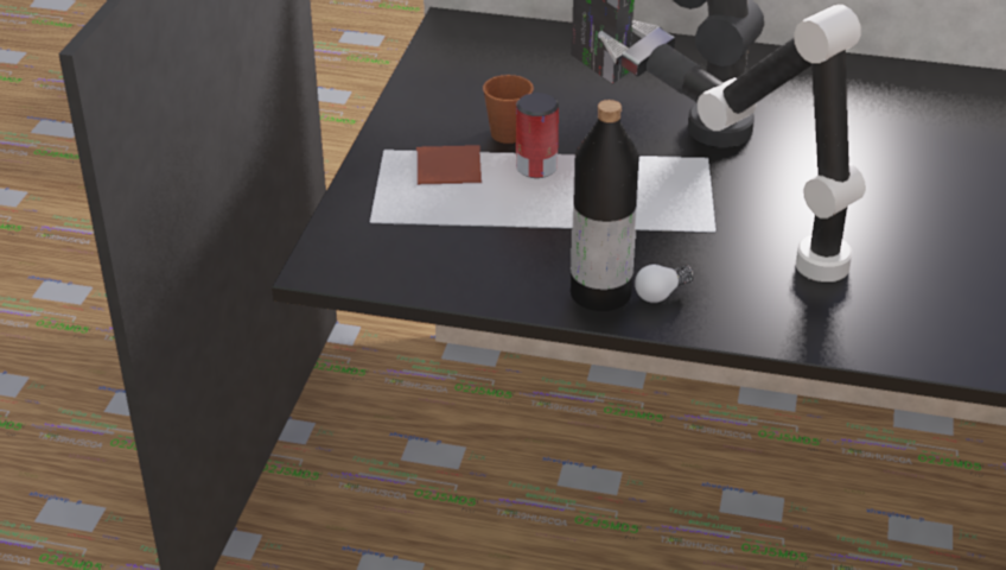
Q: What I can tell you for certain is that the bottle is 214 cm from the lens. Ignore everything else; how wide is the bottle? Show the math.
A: Depth = 214.0 cm (your figure)
Edges: (574, 204), (636, 206)
Size in pixels = sqrt((636 - 574)^2 + (206 - 204)^2) = 62 px
Focal length ≈ 1580 px
True size = depth * size in pixels / focal length = 214.0 * 62 / 1580 = 8.4 cm
